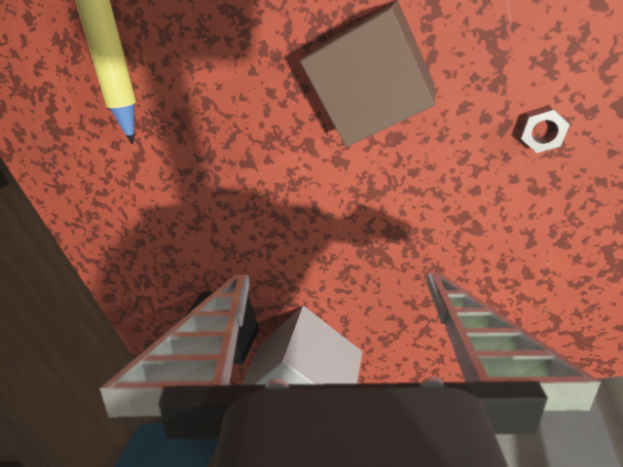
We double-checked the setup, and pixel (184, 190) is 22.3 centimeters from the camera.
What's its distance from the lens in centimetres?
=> 22.3
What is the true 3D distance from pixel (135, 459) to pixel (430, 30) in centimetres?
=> 165.1
